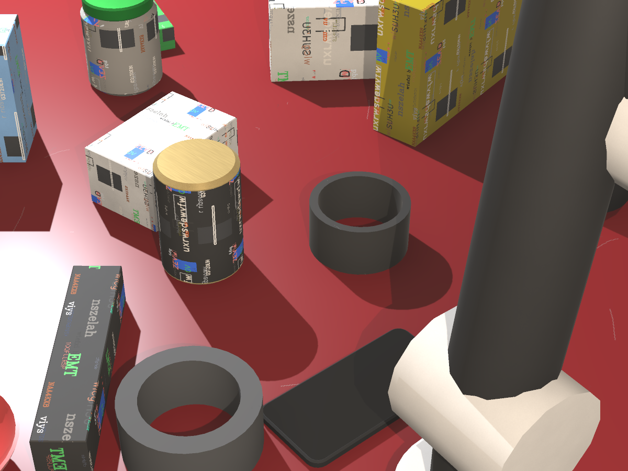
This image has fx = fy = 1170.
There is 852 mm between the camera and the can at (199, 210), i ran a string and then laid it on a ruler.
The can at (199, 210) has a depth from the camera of 852 mm.
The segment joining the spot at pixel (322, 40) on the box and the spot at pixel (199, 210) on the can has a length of 322 mm.
